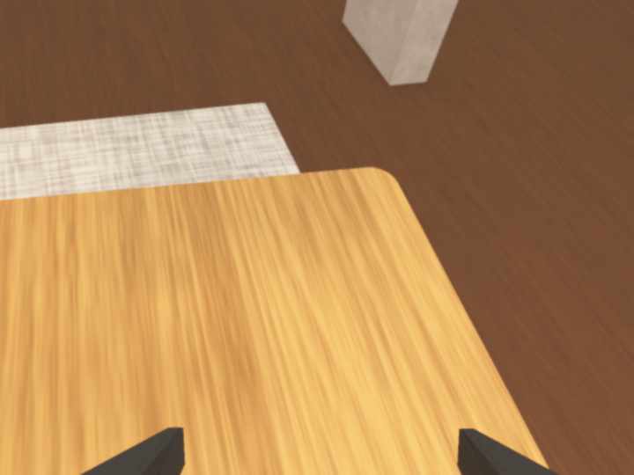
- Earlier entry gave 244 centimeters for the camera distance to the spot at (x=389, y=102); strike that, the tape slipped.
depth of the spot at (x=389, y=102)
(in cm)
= 175.5
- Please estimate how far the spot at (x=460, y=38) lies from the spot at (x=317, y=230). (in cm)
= 211.7
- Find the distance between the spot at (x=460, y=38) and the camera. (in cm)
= 214.4
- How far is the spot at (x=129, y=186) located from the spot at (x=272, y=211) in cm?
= 8.9
